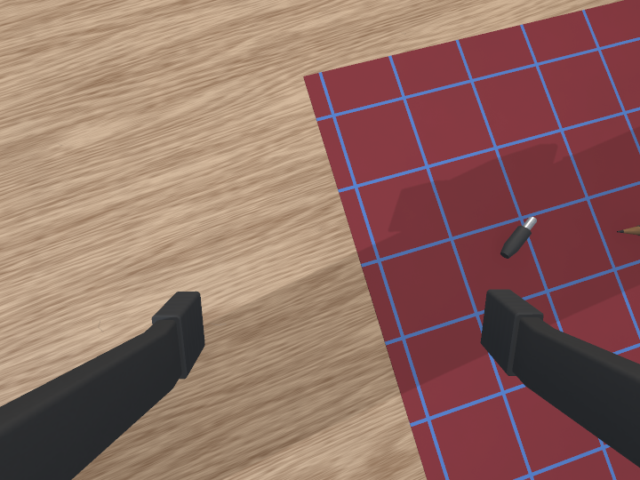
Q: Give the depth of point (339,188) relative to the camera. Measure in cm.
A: 24cm
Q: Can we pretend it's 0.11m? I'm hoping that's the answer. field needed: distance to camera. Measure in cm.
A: 24cm
